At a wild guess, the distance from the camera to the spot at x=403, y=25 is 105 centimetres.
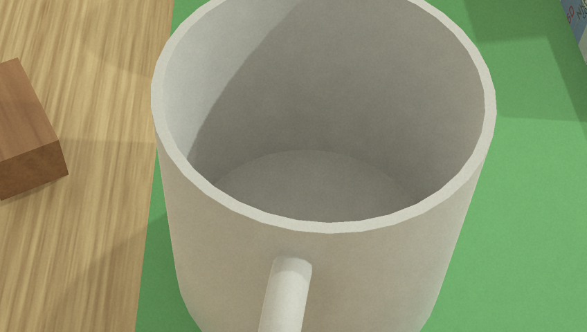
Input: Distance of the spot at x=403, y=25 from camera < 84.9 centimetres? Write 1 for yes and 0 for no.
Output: 1
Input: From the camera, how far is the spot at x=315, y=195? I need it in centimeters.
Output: 31.1 centimetres.
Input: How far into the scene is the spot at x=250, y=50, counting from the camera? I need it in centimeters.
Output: 27.4 centimetres.
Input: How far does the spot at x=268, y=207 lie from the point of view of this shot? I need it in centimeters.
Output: 30.8 centimetres.
